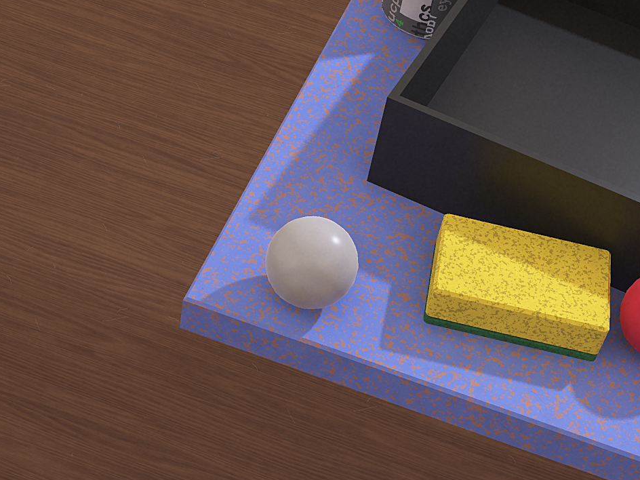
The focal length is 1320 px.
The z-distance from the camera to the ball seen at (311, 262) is 778 mm.
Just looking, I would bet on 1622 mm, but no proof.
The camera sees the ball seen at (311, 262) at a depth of 778 mm.
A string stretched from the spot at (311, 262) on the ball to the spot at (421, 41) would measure 313 mm.
